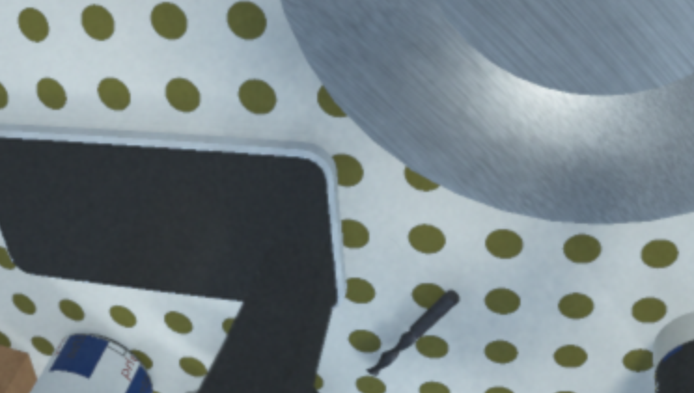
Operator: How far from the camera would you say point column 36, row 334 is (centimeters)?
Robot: around 39.4 centimeters
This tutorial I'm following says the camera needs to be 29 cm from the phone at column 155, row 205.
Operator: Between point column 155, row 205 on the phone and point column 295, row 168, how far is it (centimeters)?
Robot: around 6.3 centimeters
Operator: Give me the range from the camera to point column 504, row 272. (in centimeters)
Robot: around 30.3 centimeters
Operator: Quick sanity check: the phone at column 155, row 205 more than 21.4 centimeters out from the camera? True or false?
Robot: true
